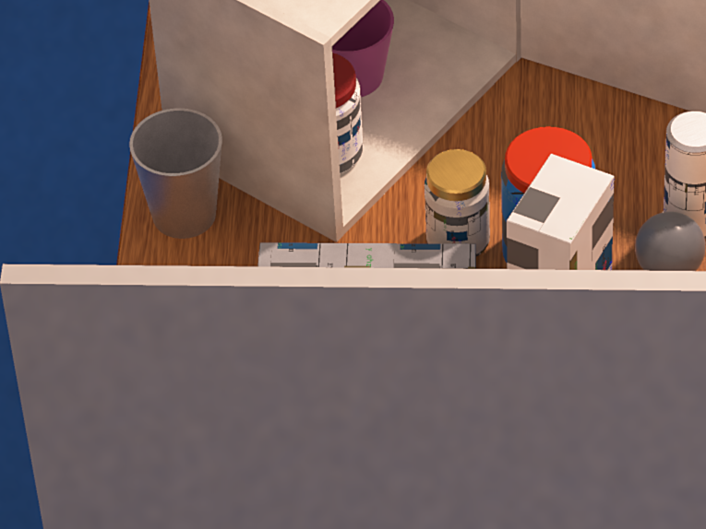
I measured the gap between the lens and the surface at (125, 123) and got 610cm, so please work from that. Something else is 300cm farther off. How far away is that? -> 910cm
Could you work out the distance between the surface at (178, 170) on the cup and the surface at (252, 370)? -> 79cm
